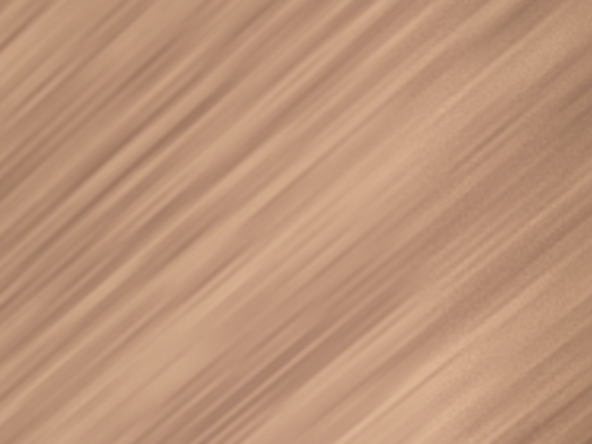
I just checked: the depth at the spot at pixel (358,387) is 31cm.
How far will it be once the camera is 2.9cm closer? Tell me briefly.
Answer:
Going by the figure you gave, it's 28.1cm.
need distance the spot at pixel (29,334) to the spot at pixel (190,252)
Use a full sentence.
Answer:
Measured in 3D, the distance from the spot at pixel (29,334) to the spot at pixel (190,252) is 5cm.
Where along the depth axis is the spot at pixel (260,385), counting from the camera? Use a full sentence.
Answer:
Measured from the camera, the spot at pixel (260,385) is 30.9cm away.
